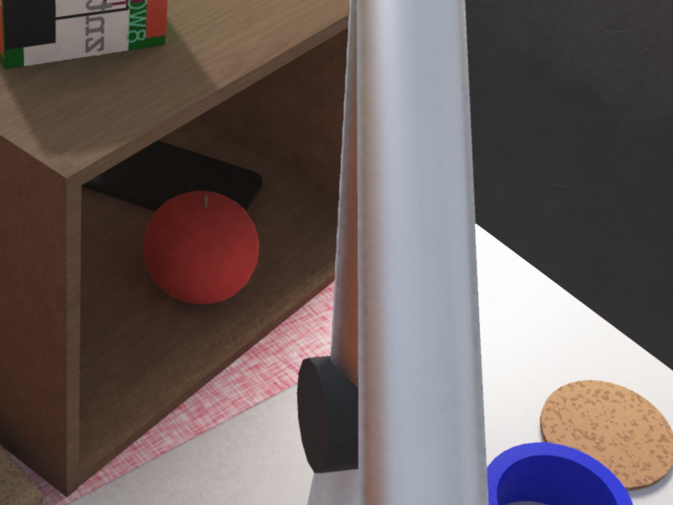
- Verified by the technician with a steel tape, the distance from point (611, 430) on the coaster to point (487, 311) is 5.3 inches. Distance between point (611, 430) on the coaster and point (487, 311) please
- 5.3 inches.
